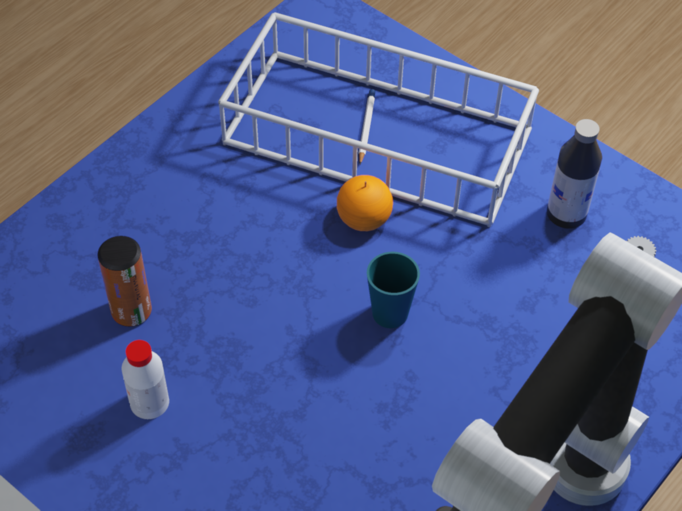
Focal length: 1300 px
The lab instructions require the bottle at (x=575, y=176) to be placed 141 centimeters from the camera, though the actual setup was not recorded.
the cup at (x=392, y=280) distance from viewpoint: 169 centimeters
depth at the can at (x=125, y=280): 161 centimeters
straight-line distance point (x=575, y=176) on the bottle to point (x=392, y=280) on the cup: 28 centimeters
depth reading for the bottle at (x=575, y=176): 171 centimeters
